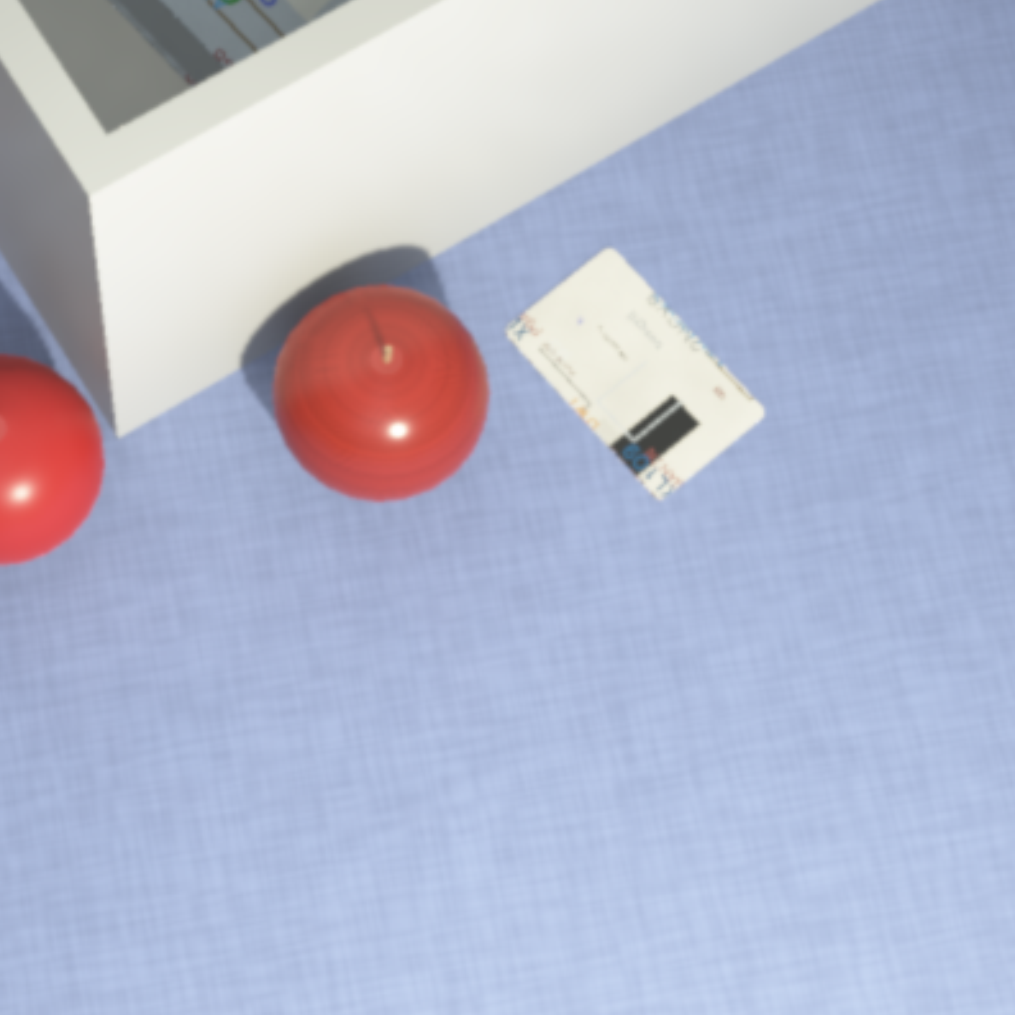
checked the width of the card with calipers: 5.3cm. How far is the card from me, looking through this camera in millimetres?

956 mm.

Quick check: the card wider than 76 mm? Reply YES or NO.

NO.

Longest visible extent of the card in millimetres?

85 mm.

